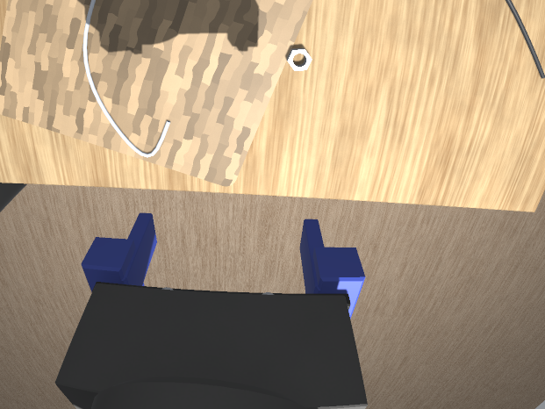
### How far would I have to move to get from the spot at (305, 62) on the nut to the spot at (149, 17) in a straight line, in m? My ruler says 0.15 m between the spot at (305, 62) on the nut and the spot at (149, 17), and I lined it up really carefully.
0.15 m

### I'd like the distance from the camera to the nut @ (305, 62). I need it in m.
The camera is 0.297 m from the nut @ (305, 62).

